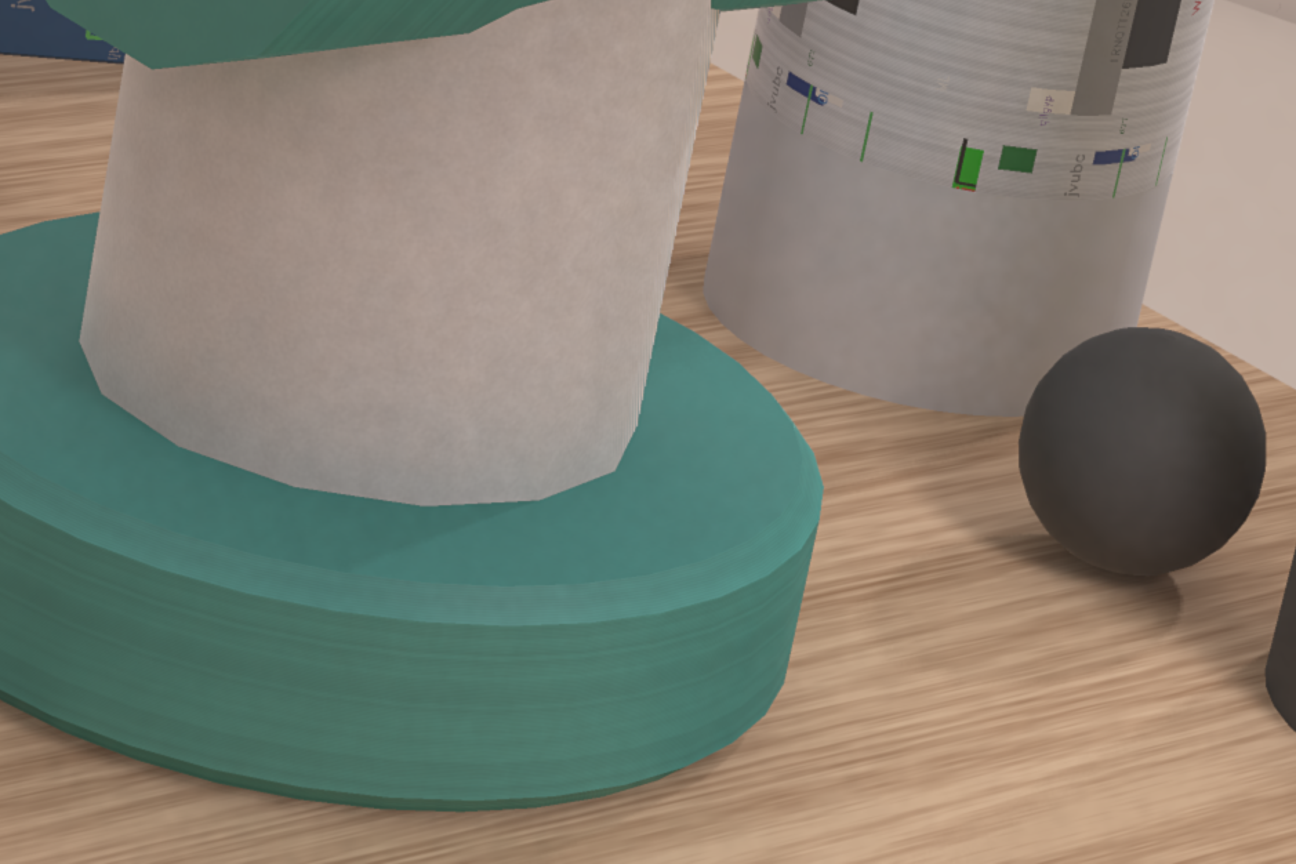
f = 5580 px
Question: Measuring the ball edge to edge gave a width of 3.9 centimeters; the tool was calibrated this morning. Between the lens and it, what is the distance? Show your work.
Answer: True size ≈ 3.9 cm (your figure)
Edges: (1019, 451), (1266, 451)
Size in the image = 1266 - 1019 = 247 px
Distance from the camera = focal length · true size / size in the image = 5580 · 3.9 / 247 = 88.1 cm
